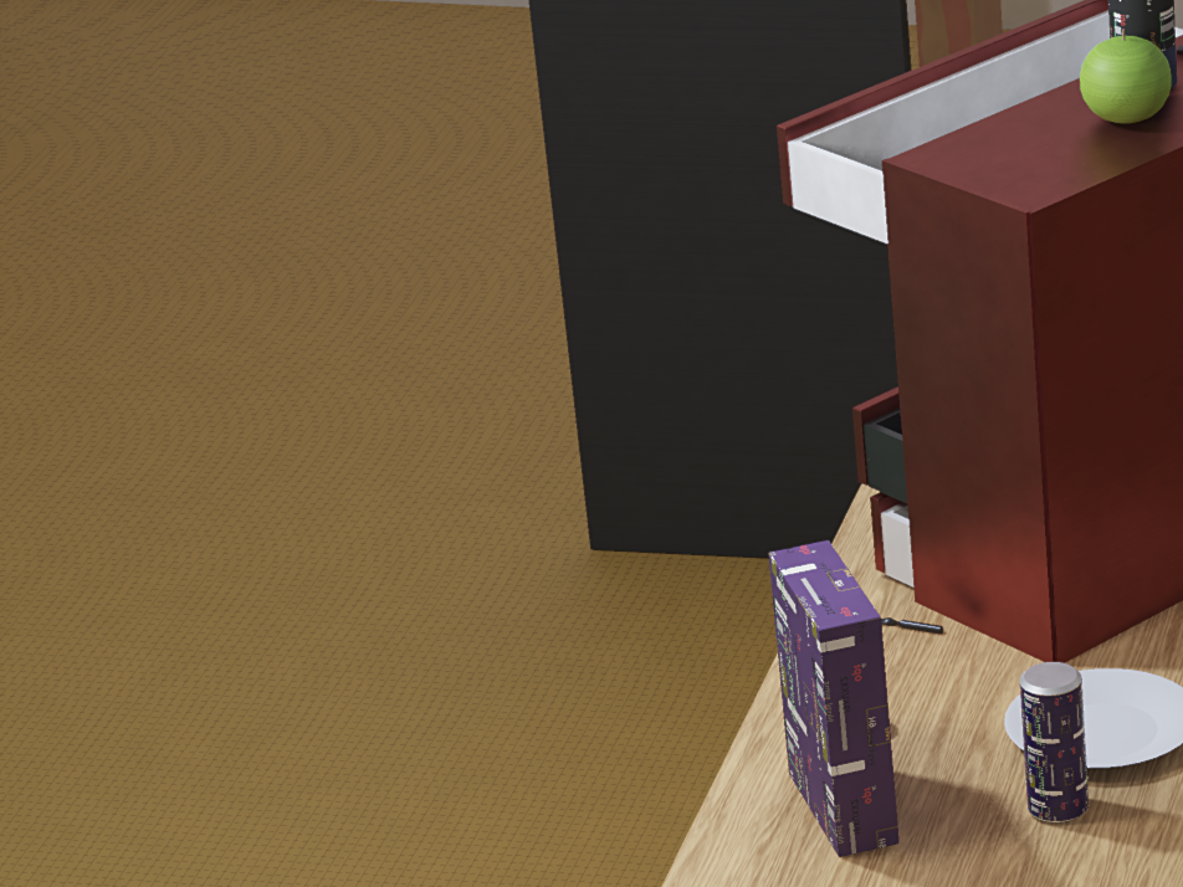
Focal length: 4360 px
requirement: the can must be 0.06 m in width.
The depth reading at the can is 3.7 m.
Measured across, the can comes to 0.05 m.
